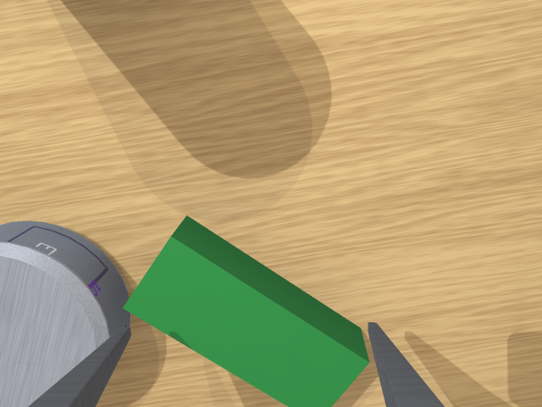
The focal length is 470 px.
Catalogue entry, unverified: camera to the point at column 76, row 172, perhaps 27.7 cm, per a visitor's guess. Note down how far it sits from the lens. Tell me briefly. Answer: The point at column 76, row 172 sits about 21.4 cm away.
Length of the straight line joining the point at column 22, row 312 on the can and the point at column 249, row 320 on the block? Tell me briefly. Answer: About 9.1 cm apart.
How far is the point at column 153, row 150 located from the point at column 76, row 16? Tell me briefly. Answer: Approximately 6.1 cm.
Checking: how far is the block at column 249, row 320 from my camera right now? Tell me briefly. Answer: Depth: 19.8 cm.
